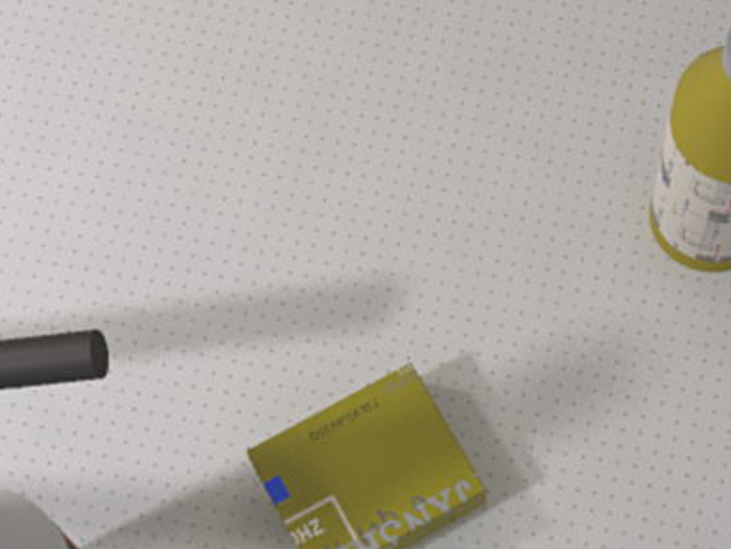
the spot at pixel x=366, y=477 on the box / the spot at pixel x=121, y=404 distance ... 14 cm.
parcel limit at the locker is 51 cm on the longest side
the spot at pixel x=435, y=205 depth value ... 90 cm.
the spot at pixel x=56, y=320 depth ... 89 cm.
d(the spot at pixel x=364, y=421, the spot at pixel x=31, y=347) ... 17 cm.
